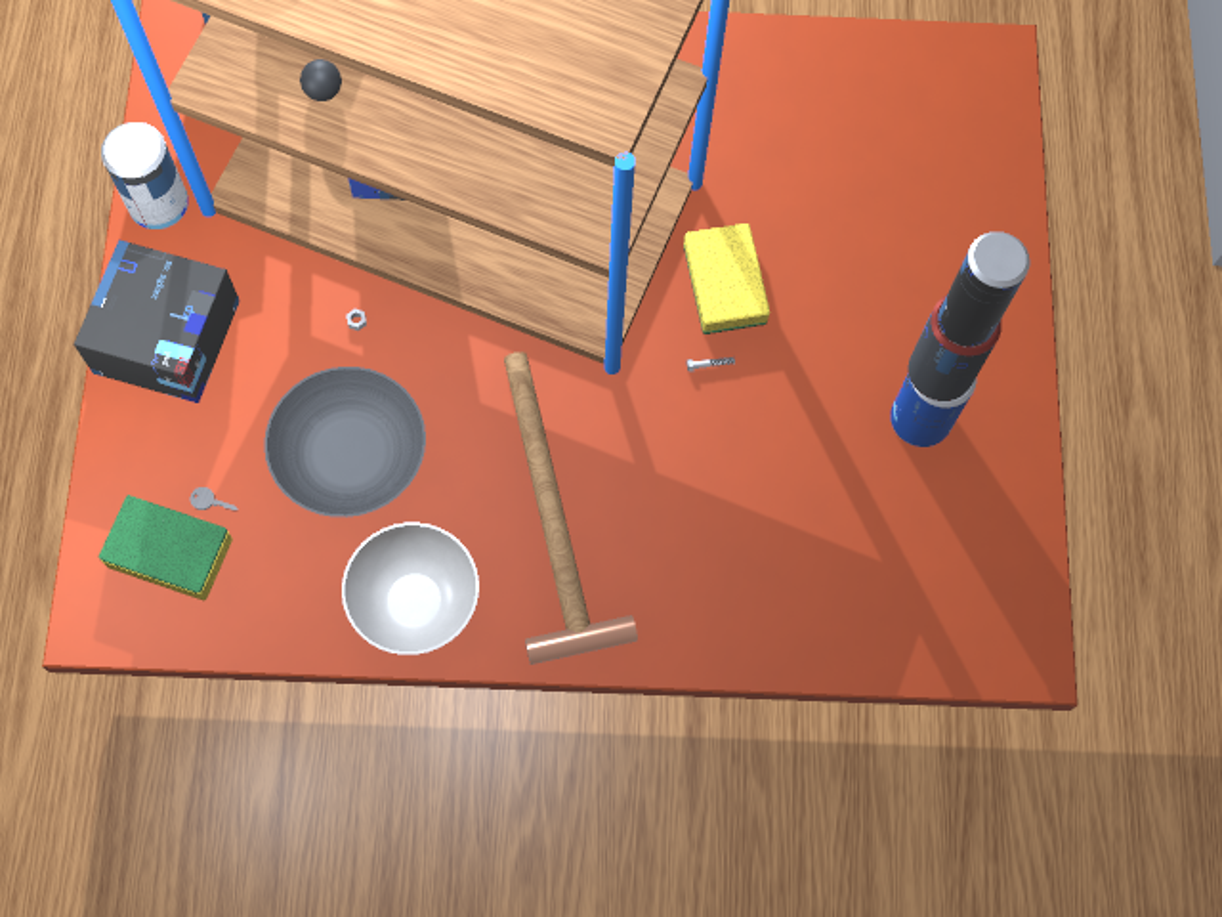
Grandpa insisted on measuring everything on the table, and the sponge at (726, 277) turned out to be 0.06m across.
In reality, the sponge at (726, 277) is 0.06m wide.
